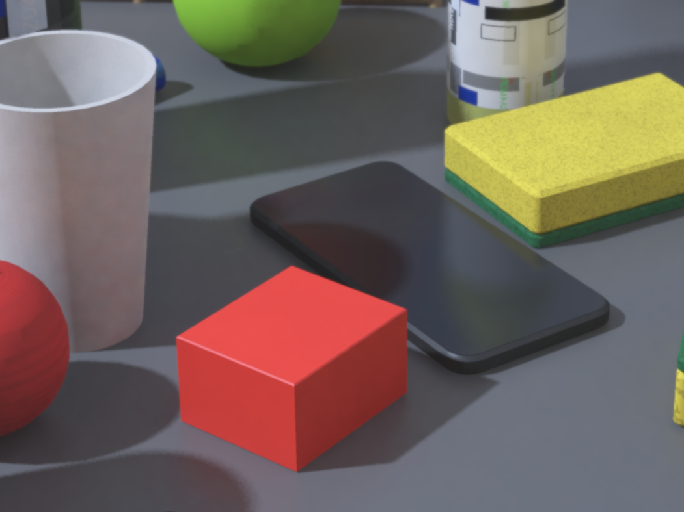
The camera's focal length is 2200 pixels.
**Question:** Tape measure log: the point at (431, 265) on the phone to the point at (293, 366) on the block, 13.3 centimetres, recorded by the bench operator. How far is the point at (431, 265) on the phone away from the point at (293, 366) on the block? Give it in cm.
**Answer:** 13.3

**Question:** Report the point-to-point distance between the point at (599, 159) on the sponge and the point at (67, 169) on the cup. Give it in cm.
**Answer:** 24

